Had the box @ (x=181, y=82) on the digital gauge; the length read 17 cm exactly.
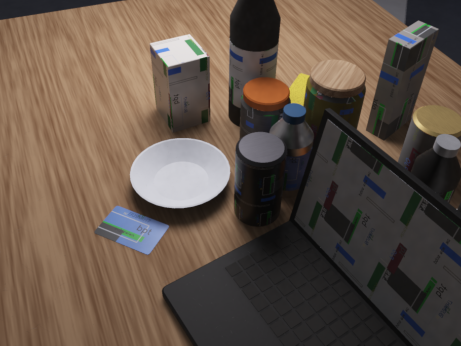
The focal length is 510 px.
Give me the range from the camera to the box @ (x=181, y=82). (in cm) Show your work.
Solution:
True size ≈ 17.0 cm (from the question)
Edge pixels: (178, 37), (187, 127)
Apparent size = √((187 - 178)² + (127 - 37)²) = 90 px
Distance = focal length · true size / apparent size = 510 · 17.0 / 90 = 96.3 cm
